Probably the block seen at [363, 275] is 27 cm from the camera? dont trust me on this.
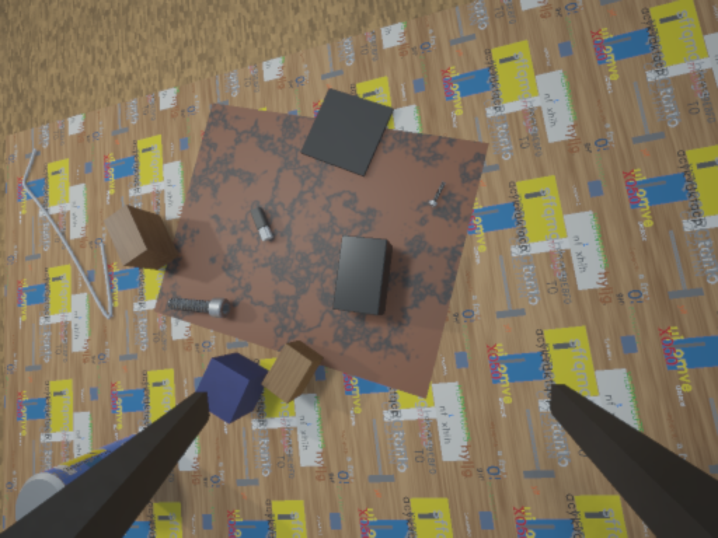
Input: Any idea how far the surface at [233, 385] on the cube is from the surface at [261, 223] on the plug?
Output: Approx. 19 cm.
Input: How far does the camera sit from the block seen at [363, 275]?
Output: Approx. 37.3 cm.
